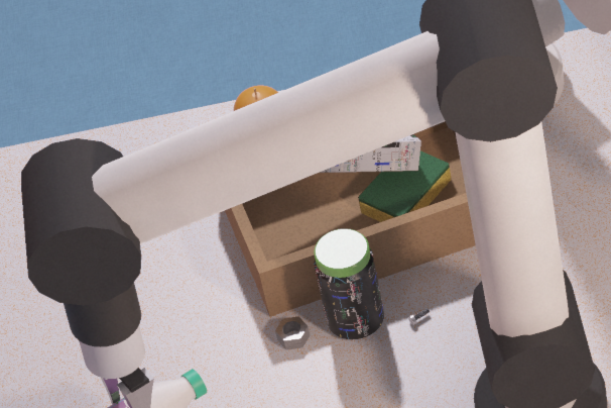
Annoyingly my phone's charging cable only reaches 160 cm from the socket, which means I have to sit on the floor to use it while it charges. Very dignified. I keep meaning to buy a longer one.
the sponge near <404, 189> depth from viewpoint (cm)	292
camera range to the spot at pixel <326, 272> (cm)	274
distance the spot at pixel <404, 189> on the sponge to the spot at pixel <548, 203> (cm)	49
